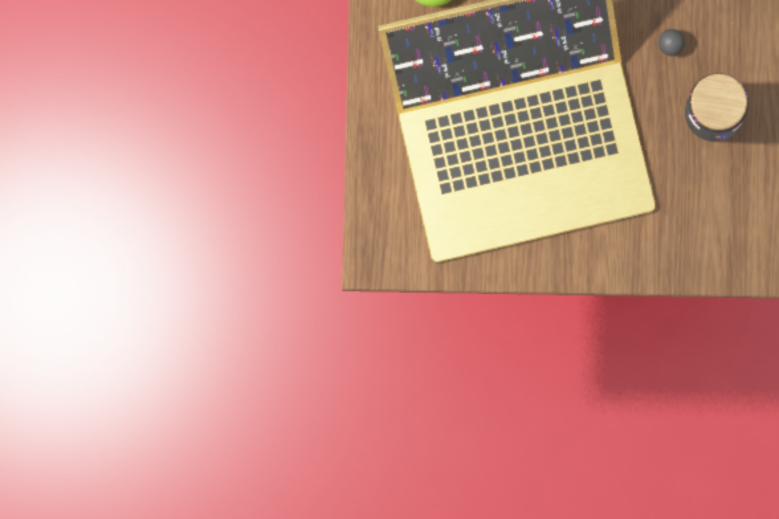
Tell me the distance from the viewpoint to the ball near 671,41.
It's 5.25 m away.
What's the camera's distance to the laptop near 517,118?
Roughly 5.26 m from the viewpoint.
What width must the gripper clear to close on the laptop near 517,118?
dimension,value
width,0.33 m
0.33 m
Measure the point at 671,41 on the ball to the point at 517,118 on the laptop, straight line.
I get 0.25 m.
